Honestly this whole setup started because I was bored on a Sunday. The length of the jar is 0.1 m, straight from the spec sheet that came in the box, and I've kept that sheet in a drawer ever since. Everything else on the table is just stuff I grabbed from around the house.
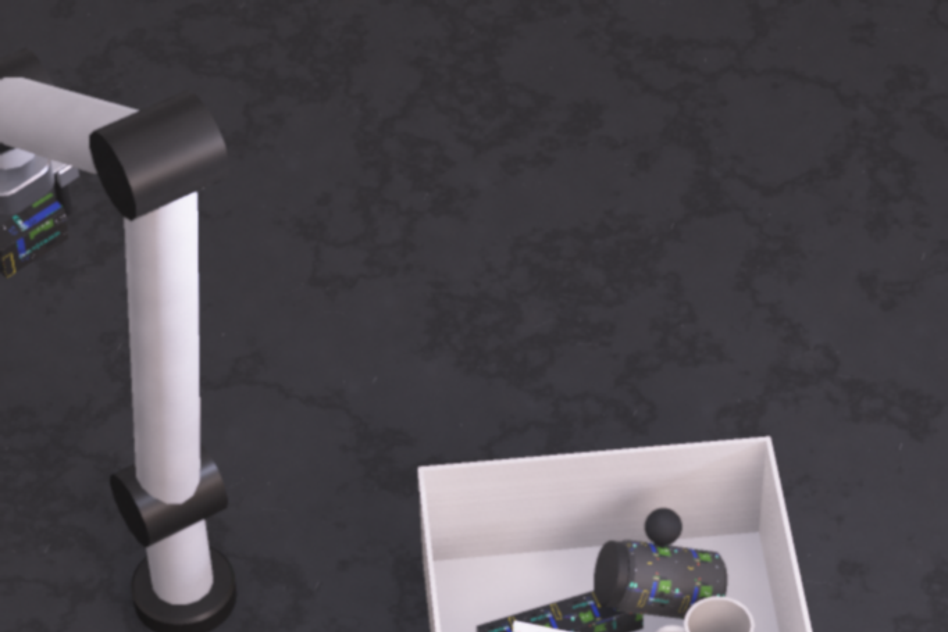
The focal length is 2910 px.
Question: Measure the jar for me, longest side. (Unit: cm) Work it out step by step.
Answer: Real span = 10.0 cm (as stated)
So the length is 10.0 cm.
